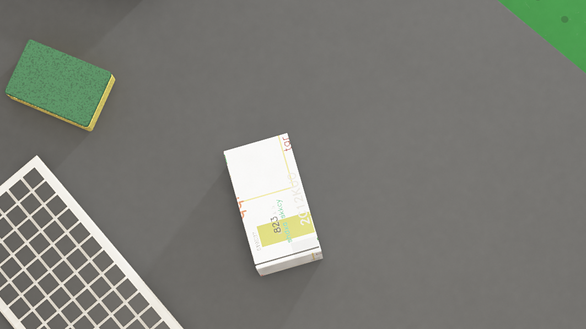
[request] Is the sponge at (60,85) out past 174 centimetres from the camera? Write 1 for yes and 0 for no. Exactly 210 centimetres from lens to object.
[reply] 1
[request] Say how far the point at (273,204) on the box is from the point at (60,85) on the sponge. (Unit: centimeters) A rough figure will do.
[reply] 35 centimetres
